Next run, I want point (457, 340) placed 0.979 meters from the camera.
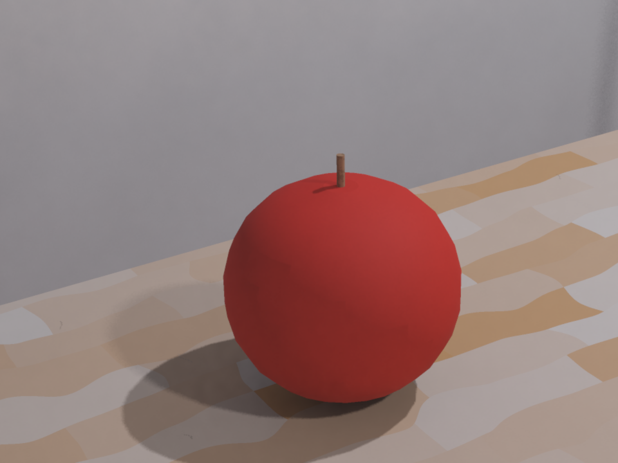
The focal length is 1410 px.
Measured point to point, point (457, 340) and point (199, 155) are 0.282 meters apart.
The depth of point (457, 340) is 0.479 meters.
